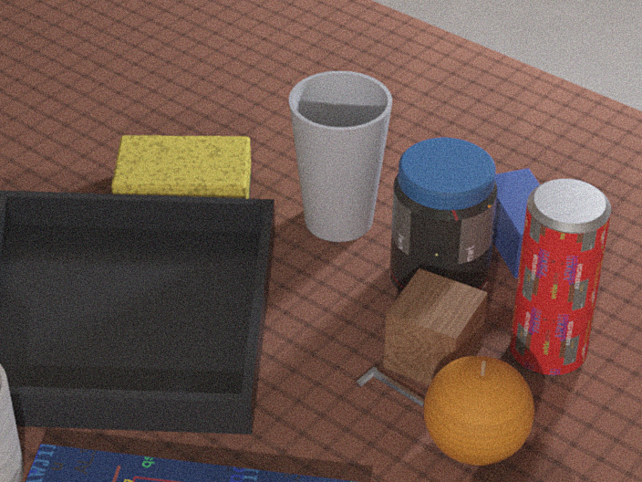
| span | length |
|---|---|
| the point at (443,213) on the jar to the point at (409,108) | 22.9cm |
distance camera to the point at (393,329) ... 83.4cm.
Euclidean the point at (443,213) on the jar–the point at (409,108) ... 22.9cm.
